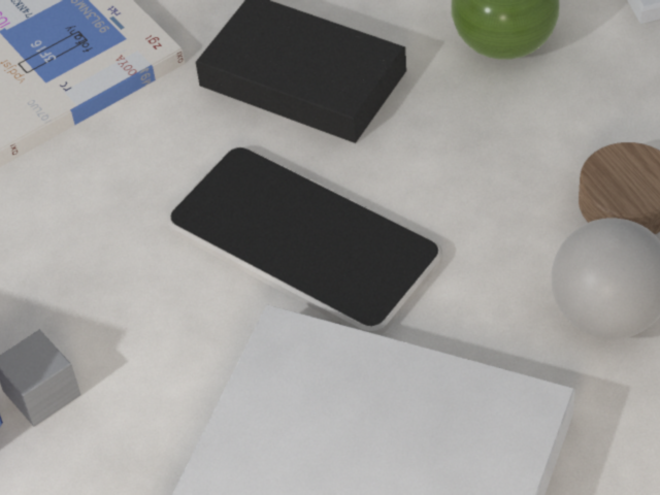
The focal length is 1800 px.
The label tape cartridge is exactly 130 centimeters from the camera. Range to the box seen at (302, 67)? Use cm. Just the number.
103.1
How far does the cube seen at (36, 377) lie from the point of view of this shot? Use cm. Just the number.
89.8
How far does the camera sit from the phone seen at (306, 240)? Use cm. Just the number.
96.9
